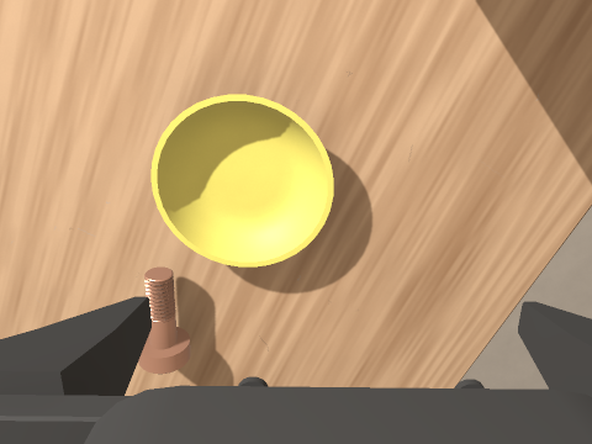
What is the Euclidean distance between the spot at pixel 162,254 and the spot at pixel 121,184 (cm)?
about 4.6 centimeters
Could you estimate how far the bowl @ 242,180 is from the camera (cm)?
about 25.9 centimeters
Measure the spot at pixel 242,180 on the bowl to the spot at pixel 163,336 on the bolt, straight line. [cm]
about 10.1 centimeters
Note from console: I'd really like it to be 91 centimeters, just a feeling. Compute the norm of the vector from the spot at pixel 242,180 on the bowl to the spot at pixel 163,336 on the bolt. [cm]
about 10.1 centimeters
